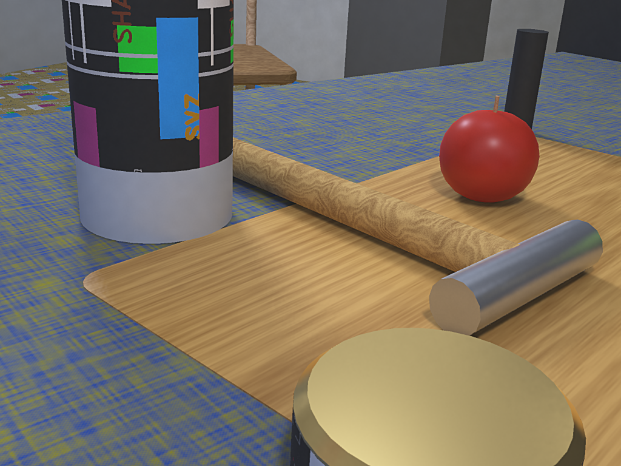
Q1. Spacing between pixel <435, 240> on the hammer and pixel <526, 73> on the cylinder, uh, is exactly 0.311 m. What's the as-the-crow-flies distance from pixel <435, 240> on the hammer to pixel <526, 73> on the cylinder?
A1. 0.311 m

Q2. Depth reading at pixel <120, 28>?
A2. 0.34 m

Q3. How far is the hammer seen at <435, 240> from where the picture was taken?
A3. 0.362 m

